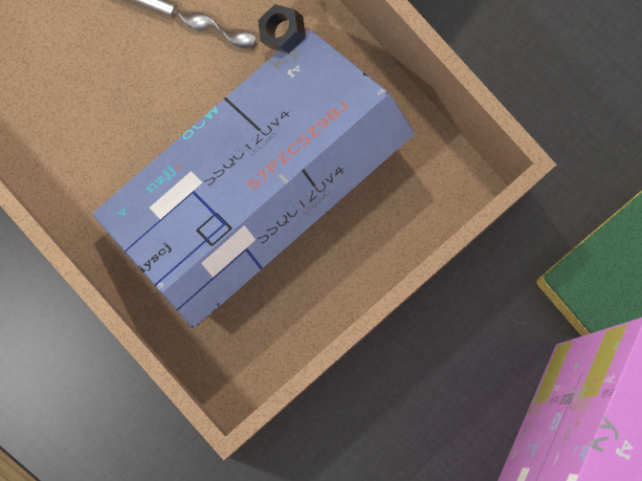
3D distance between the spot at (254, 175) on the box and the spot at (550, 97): 21.8 centimeters
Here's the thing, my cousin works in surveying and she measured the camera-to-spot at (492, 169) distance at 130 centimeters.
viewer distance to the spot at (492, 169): 130 centimeters
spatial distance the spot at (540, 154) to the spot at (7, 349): 37.3 centimeters
